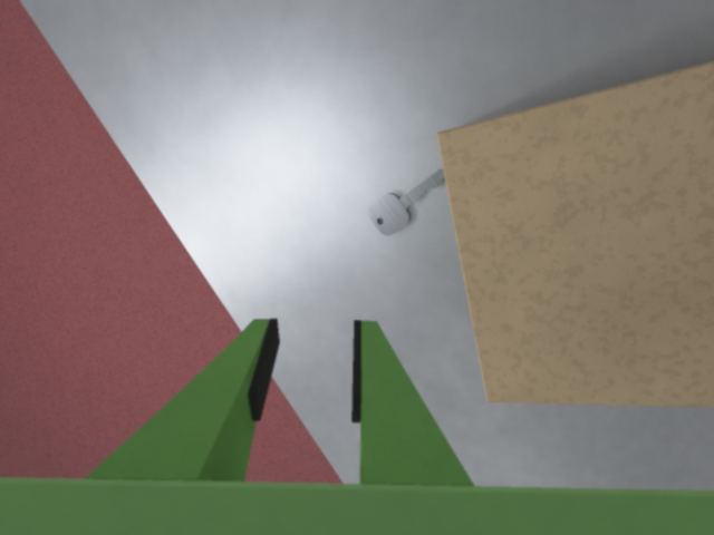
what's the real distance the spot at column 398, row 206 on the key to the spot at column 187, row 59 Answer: 16.1 centimeters
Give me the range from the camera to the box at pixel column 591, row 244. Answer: 15.7 centimeters
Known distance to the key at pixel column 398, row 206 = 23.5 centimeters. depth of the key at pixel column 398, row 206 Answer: 23.5 centimeters
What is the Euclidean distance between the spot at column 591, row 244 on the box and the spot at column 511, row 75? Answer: 9.3 centimeters
